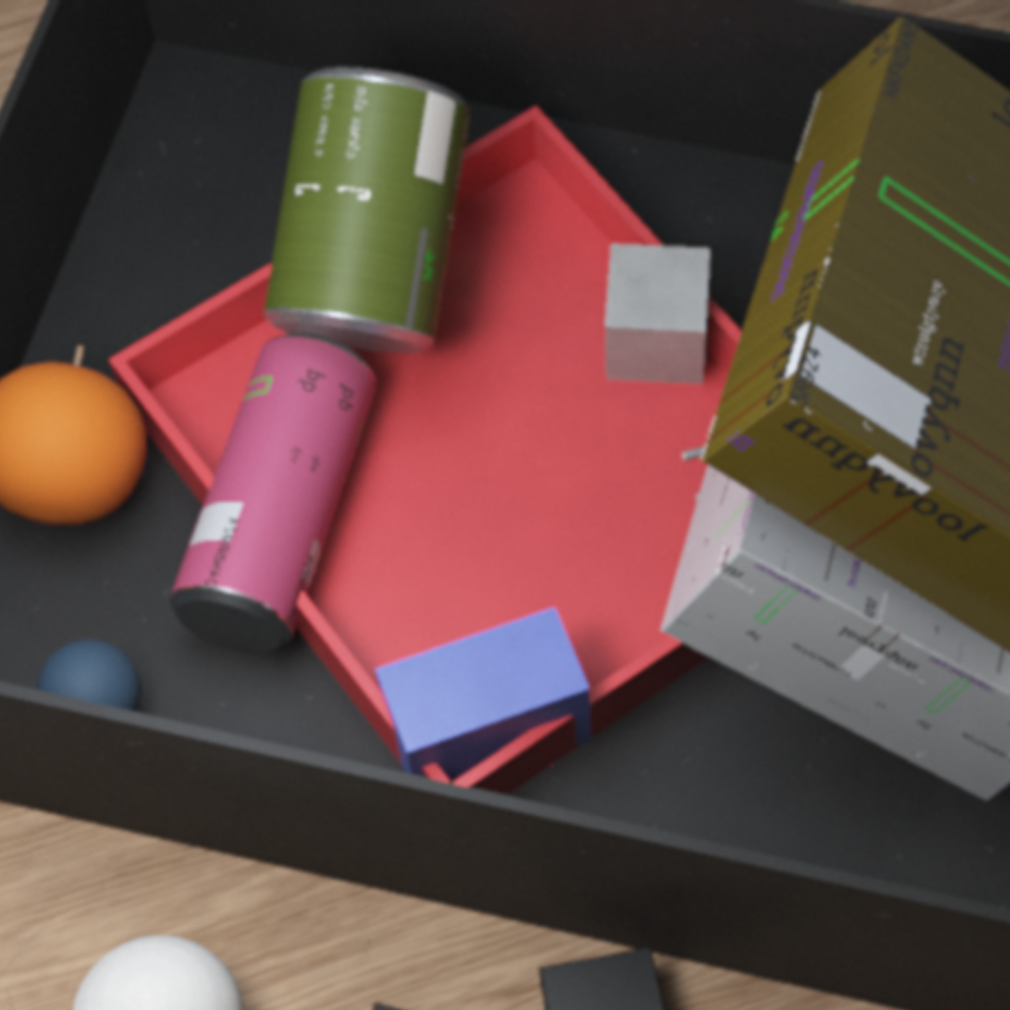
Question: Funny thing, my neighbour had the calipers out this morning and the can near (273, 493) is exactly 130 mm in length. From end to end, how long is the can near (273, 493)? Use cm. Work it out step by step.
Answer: Actual span ≈ 13.0 cm (from the question)
There's nothing to calculate: the length is 13.0 cm.
